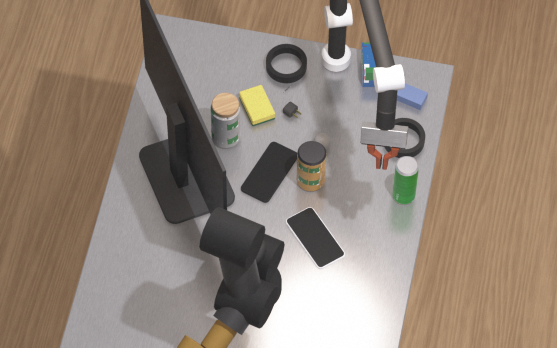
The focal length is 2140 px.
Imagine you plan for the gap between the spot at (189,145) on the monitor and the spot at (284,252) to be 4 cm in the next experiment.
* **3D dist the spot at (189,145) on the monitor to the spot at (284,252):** 34 cm
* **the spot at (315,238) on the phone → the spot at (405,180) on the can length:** 24 cm
